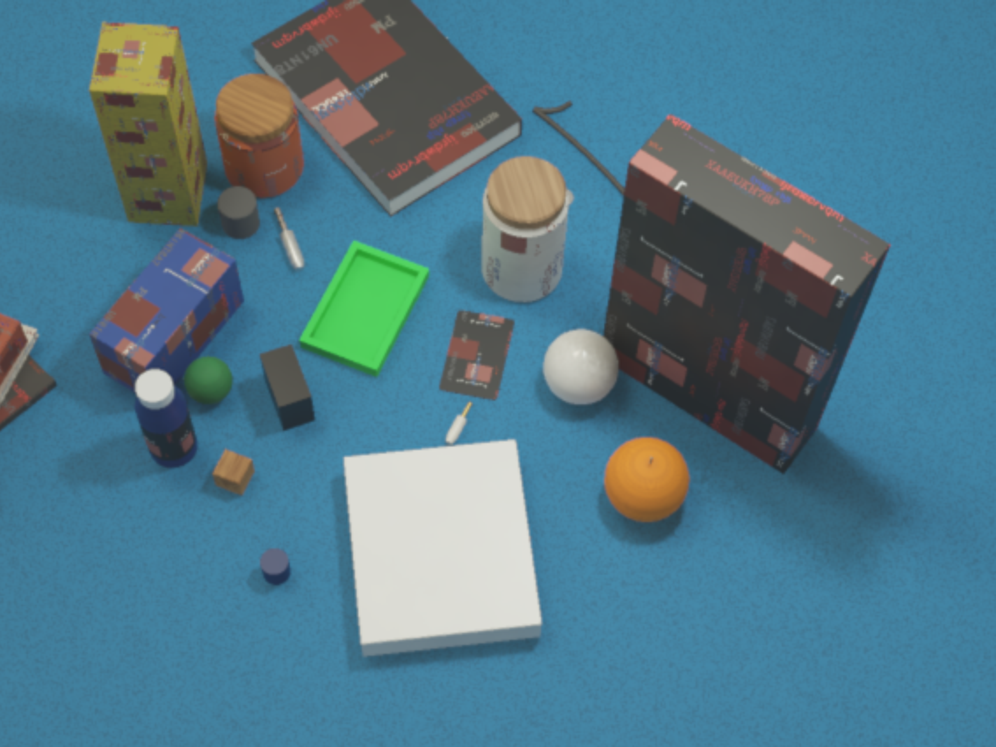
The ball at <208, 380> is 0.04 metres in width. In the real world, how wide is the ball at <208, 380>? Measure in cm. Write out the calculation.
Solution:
Real size ~ 4.0 cm (as stated)
Answer: 4.0 cm
